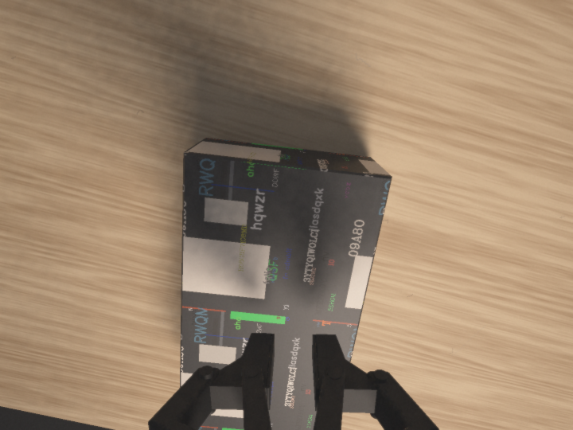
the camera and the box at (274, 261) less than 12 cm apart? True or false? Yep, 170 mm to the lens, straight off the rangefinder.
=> False
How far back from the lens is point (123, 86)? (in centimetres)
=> Depth: 18.7 cm.
